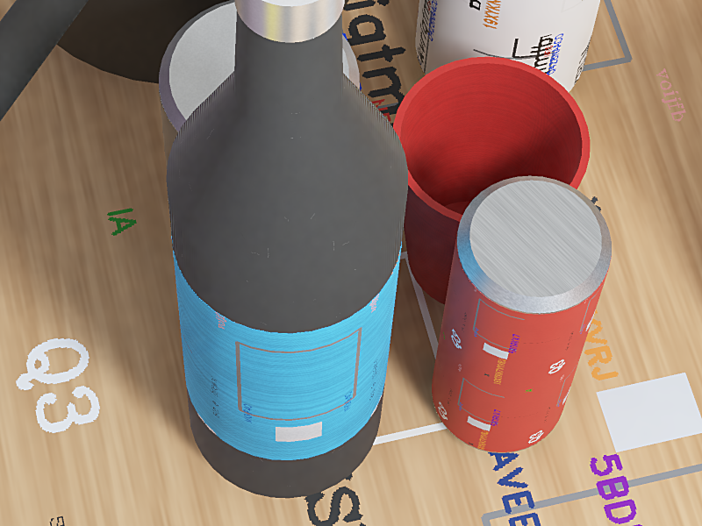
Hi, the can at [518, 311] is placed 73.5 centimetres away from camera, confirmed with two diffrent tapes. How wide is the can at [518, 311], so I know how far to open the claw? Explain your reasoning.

Distance: about 73.5 cm (your figure)
Edges: (446, 297), (587, 332)
Span in the image = sqrt((587 - 446)^2 + (332 - 297)^2) = 145 px
Focal length: about 2020 px
Real span = distance * span in the image / focal length = 73.5 * 145 / 2020 = 5.3 cm
